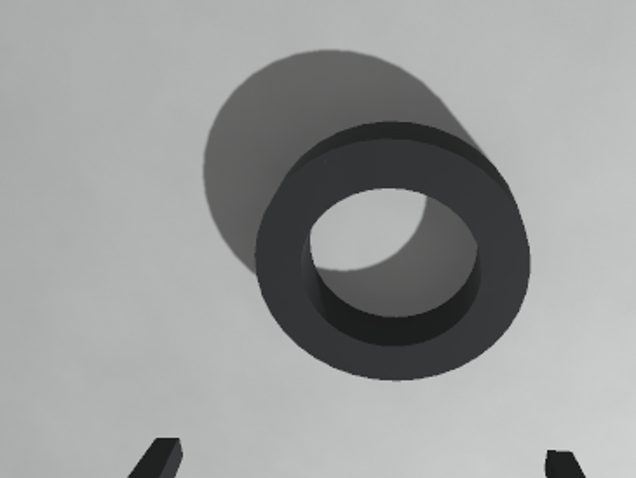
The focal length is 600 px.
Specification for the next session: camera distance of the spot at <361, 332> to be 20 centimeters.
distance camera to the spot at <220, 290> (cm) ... 30
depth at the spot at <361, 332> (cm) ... 28
